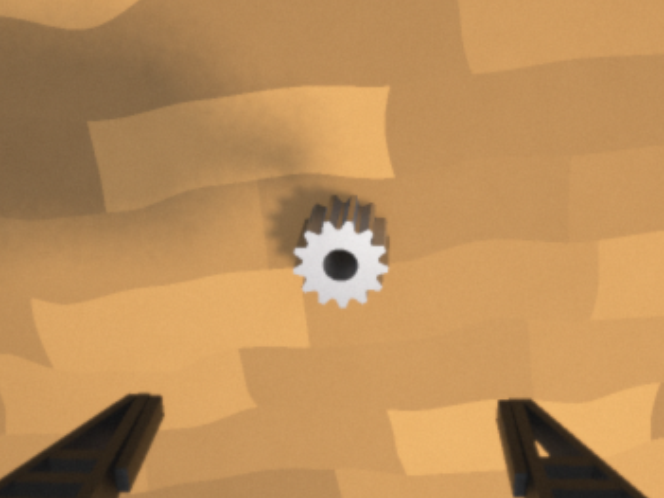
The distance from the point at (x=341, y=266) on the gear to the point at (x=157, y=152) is 58 mm.
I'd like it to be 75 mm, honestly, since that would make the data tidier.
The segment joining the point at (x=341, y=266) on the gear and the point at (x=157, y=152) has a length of 58 mm.
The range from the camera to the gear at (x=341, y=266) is 202 mm.
